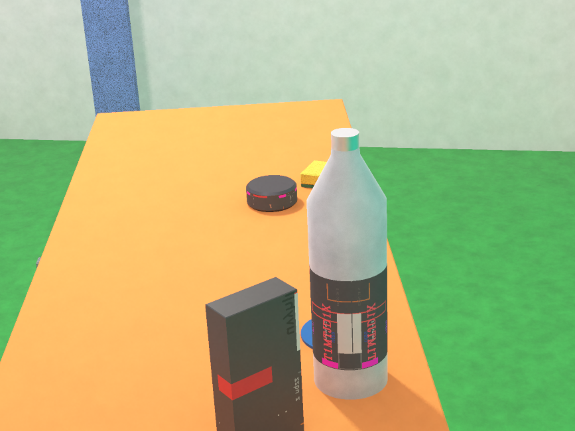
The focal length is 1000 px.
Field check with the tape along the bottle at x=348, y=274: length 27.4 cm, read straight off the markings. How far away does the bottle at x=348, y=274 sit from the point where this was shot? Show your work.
Actual size = 27.4 cm, as given
Edges: (345, 128), (349, 399)
Size in pixels = sqrt((349 - 345)^2 + (399 - 128)^2) = 271 px
Distance from the camera = focal length * actual size / size in pixels = 1000 * 27.4 / 271 = 101.1 cm
